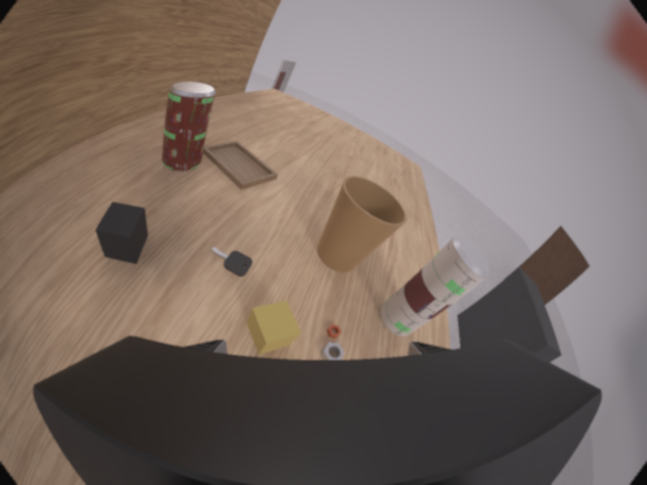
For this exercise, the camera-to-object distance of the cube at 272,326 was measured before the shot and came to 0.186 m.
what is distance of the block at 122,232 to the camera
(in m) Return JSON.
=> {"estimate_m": 0.165}
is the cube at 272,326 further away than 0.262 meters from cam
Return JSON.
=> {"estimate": false}
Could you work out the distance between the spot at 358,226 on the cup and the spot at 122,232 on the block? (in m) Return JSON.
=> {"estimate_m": 0.23}
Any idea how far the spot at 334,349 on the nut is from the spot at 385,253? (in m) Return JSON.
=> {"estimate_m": 0.199}
